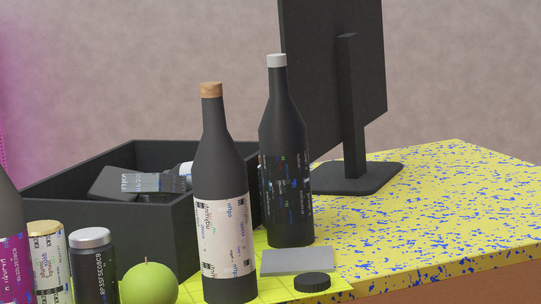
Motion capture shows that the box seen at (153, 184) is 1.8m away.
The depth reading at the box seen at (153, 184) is 1.8m.
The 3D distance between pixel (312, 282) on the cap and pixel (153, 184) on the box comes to 0.36m.
